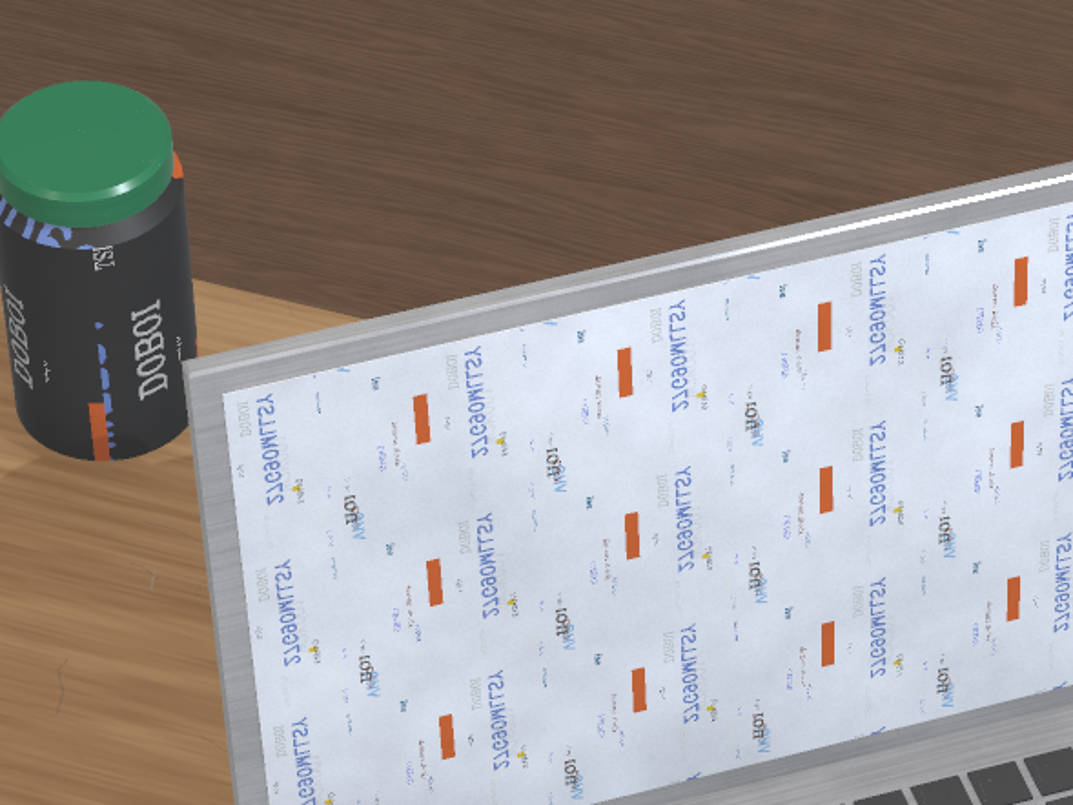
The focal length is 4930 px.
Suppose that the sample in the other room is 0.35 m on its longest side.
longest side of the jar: 0.13 m
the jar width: 0.06 m
